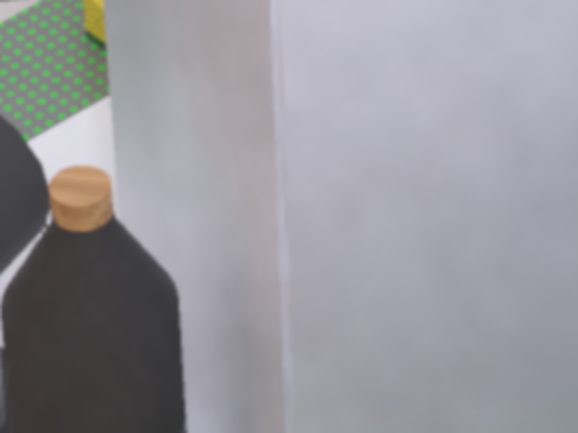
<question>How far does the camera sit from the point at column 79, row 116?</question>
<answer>Around 2.5 meters</answer>
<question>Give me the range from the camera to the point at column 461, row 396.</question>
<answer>Around 2.1 meters</answer>
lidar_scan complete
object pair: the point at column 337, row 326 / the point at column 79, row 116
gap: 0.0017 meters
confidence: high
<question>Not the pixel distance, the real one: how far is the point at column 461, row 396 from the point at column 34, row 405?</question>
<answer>Around 0.2 meters</answer>
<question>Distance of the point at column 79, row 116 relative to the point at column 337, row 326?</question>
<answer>Roughly 0.5 meters. The 0.0017 meters figure must have the wrong number or unit.</answer>
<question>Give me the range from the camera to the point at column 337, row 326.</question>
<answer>Around 2 meters</answer>
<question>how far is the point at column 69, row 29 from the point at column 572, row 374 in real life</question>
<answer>Around 0.6 meters</answer>
